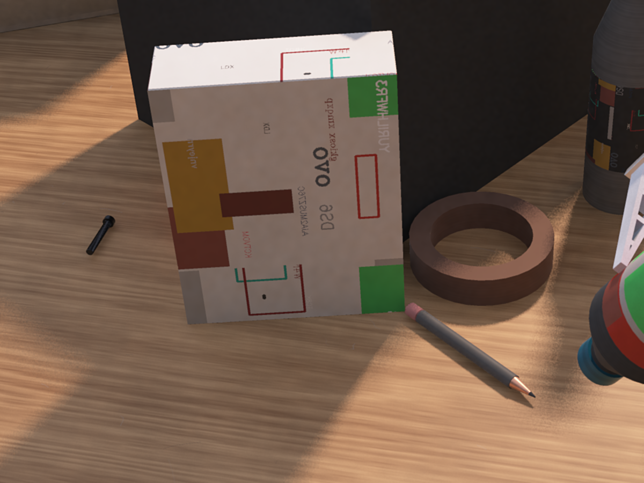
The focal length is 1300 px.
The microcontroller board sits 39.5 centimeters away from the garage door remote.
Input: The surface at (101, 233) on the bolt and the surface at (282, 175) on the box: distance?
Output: That's roughly 22.2 centimeters.
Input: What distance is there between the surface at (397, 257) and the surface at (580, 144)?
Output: roughly 26.2 centimeters
